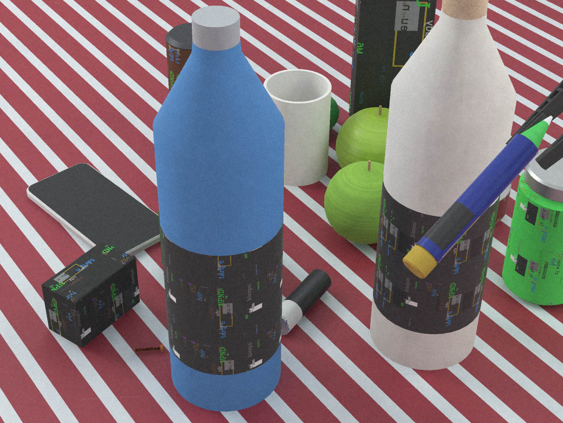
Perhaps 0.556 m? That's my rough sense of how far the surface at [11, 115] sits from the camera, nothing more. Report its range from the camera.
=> About 1.123 m from the camera.
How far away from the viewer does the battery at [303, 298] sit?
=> 0.86 m.
